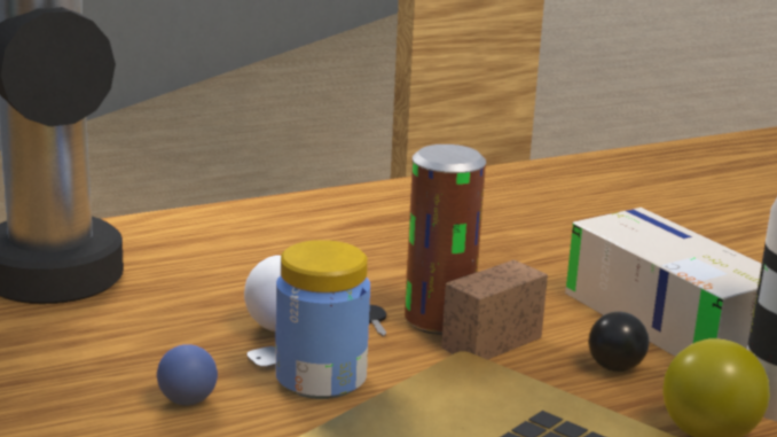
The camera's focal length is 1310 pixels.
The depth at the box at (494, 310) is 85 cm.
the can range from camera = 86 cm
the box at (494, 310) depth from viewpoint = 85 cm
